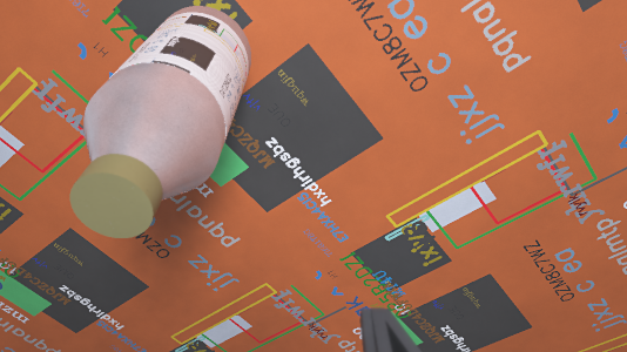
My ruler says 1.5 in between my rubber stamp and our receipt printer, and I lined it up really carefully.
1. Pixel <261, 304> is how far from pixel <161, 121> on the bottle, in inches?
11.2
